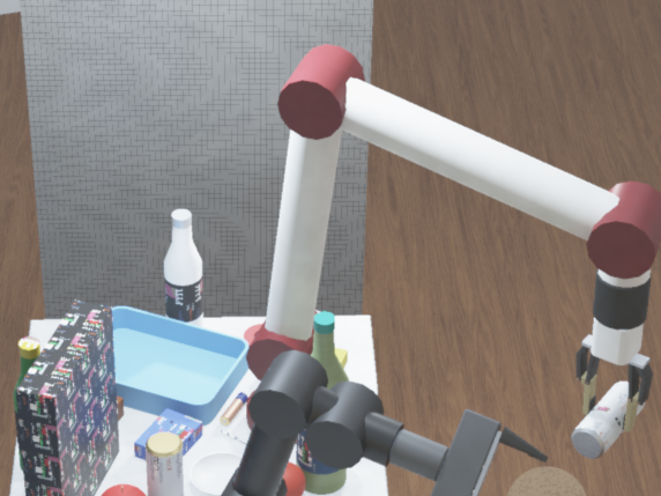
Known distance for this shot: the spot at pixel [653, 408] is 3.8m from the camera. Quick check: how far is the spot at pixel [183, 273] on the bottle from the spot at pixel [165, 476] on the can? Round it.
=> I get 0.4m.
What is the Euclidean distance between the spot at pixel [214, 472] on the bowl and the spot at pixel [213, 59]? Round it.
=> 0.6m
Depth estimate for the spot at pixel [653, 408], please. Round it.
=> From what you told me, 3.8m.
